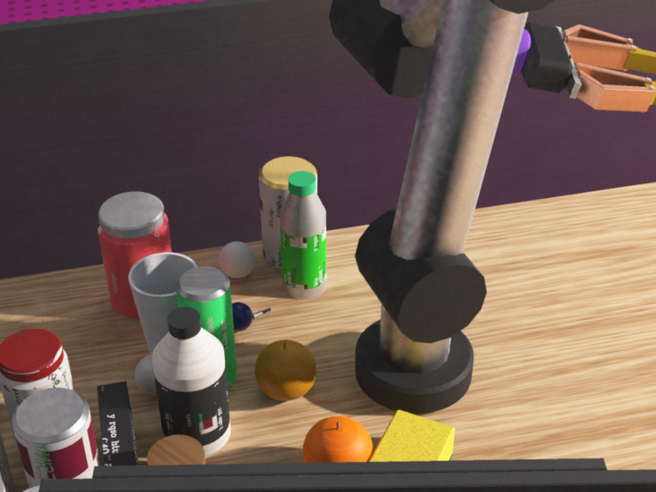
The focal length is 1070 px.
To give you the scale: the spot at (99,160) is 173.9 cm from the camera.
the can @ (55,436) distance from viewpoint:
106.4 cm
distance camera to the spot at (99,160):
173.9 cm
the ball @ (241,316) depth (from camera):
137.8 cm
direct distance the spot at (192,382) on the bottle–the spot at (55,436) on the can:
16.2 cm
